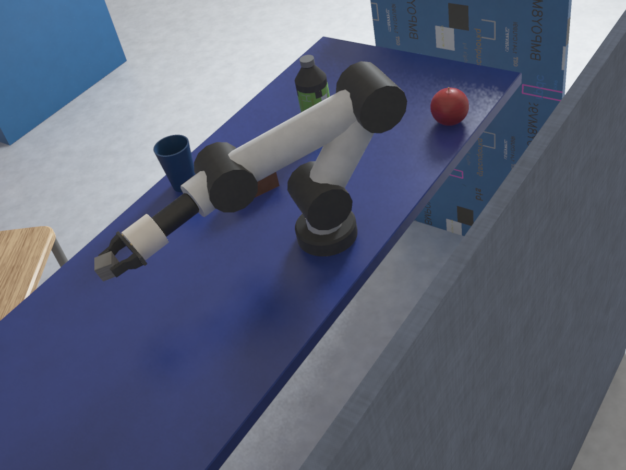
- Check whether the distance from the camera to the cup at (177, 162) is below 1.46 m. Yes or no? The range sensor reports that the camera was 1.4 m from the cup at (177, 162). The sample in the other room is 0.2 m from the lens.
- yes
